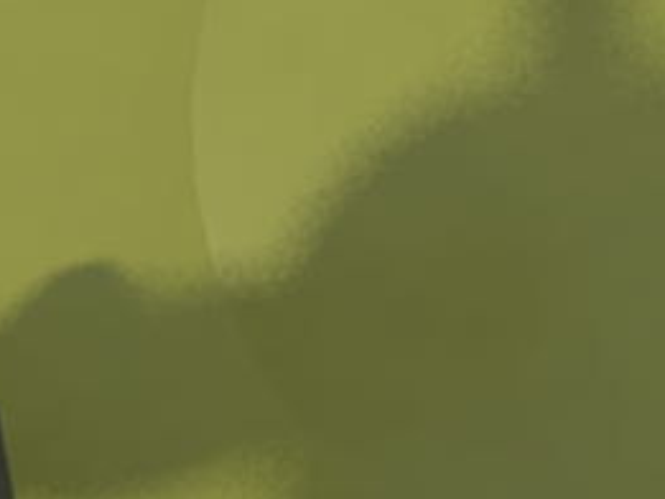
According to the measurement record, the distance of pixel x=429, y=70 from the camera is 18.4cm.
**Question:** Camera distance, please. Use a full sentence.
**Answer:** The depth at pixel x=429, y=70 is 18.4cm.

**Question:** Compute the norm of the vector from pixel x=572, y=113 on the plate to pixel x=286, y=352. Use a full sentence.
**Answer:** From pixel x=572, y=113 on the plate to pixel x=286, y=352 it is 6cm.

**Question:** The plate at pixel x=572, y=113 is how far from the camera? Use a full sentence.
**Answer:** Measured from the camera, the plate at pixel x=572, y=113 is 18.8cm away.

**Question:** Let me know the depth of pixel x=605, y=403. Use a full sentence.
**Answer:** Relative to the camera, pixel x=605, y=403 sits at a depth of 19.6cm.

